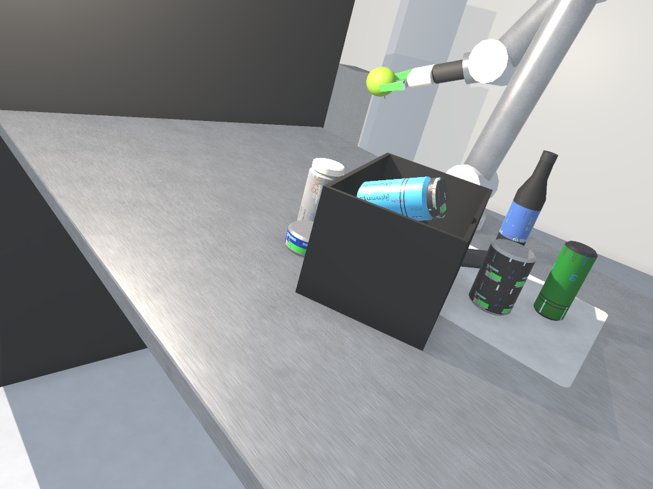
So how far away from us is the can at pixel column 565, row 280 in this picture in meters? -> 0.821 meters
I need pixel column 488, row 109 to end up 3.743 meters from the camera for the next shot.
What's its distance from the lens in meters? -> 4.06 meters
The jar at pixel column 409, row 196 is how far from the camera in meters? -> 0.672 meters
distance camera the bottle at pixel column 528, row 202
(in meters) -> 1.021 meters
